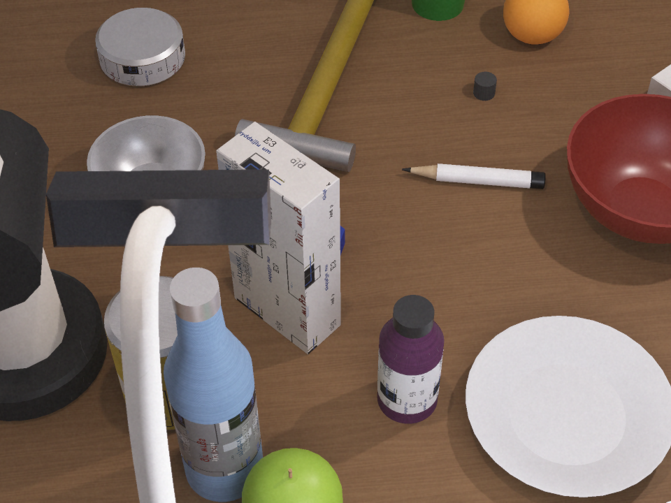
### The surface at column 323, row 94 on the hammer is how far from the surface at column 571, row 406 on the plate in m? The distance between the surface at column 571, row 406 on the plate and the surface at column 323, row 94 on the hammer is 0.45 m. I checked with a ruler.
0.45

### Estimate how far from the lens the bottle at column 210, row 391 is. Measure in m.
0.91

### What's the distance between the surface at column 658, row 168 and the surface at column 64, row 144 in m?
0.641

